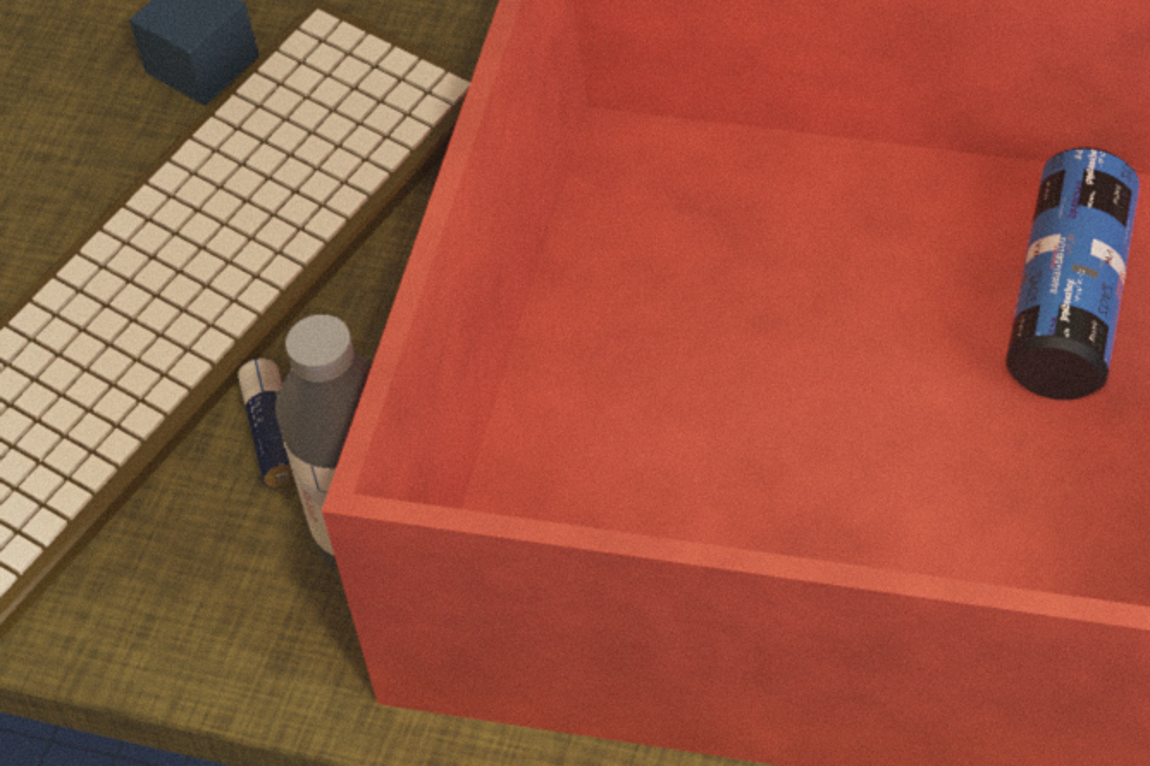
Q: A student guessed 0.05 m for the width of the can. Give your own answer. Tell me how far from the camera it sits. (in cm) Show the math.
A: True size ~ 5.2 cm
Edge pixels: (1025, 264), (1123, 283)
Size in pixels = sqrt((1123 - 1025)**2 + (283 - 264)**2) = 100 px
Focal length ~ 3180 px
Depth = focal length * true size / size in pixels = 3180 * 5.2 / 100 = 165.4 cm
